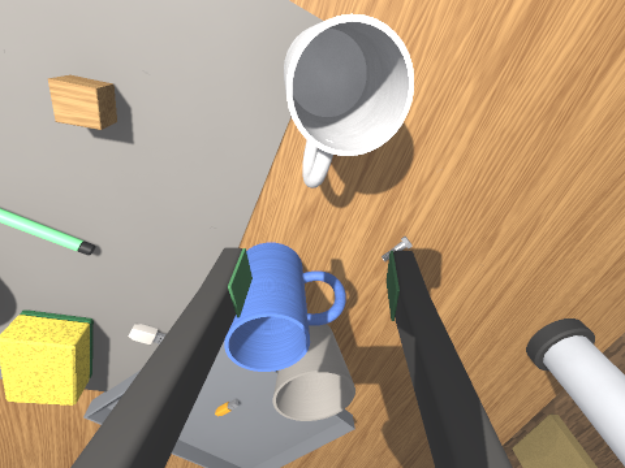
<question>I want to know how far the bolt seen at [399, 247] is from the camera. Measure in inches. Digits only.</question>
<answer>13</answer>
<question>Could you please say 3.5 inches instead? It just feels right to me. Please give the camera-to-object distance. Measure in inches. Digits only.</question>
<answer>13</answer>
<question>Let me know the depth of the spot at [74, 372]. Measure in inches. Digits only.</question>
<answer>13.3</answer>
